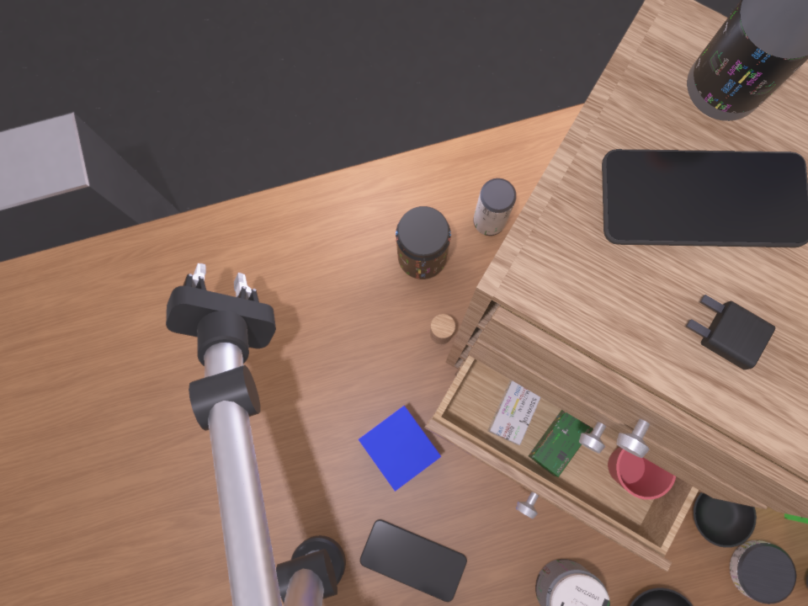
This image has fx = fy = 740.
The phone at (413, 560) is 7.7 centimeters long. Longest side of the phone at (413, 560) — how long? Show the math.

True size = 7.7 cm (as stated)
So the length is 7.7 cm.
